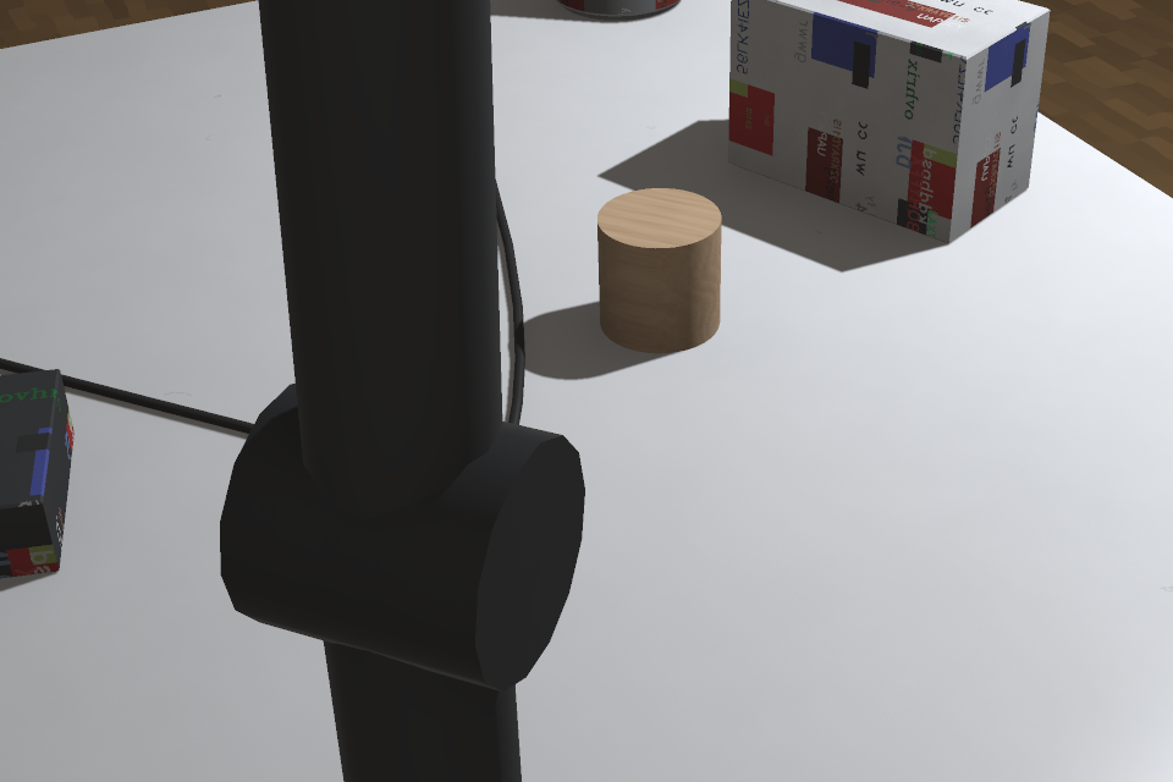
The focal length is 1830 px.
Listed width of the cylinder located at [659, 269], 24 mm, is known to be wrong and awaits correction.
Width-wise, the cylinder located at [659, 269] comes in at 46 mm.
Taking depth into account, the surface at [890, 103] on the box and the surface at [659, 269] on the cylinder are 141 mm apart.
